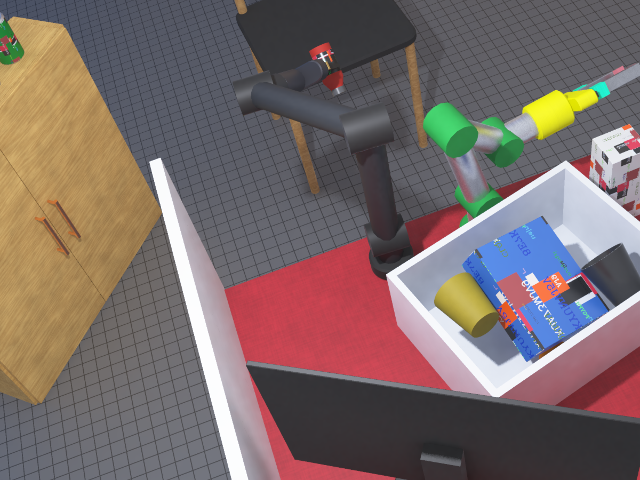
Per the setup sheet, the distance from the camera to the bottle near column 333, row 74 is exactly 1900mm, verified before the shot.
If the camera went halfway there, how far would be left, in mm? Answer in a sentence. It works out to 950mm.
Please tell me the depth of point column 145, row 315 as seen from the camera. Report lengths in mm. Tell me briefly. 2716mm.
